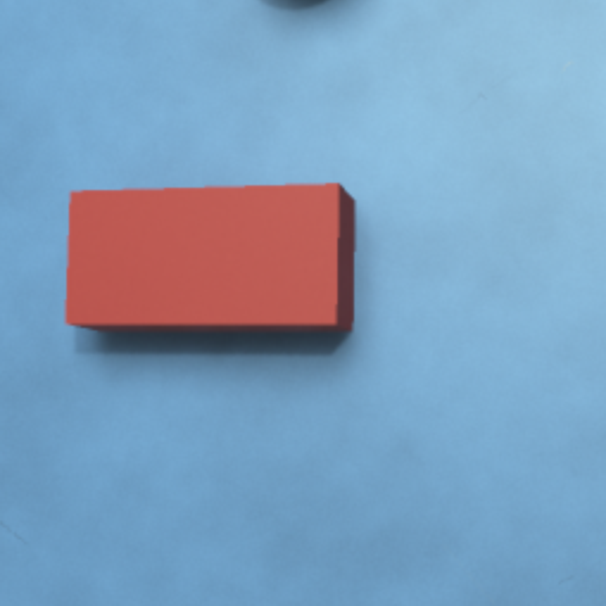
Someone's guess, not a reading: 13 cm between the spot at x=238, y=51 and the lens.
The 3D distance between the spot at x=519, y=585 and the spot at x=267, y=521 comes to 8.2 cm.
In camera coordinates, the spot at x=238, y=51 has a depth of 41.4 cm.
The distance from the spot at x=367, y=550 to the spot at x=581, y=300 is 10.3 cm.
